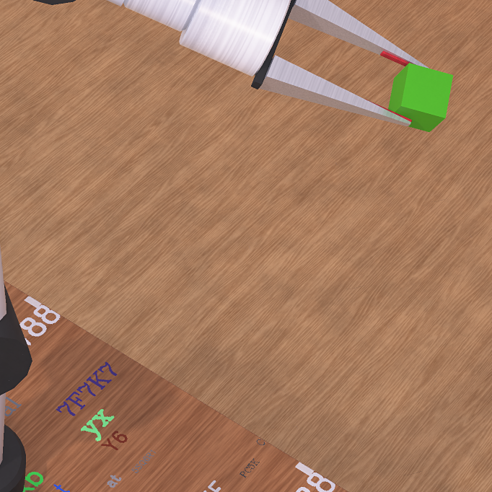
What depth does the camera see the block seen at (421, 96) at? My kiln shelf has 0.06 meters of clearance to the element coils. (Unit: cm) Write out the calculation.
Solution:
Real span ≈ 4.3 cm
Edge pixels: (391, 90), (447, 104)
Apparent span = √((447 − 391)² + (104 − 90)²) = 58 px
Focal length ≈ 1910 px
Depth = focal length × real span / apparent span = 1910 × 4.3 / 58 = 141.6 cm
